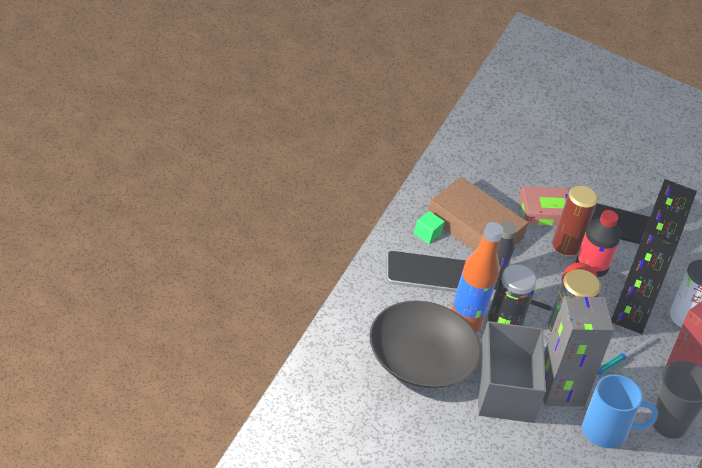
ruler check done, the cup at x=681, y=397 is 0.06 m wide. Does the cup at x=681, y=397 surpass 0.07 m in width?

no

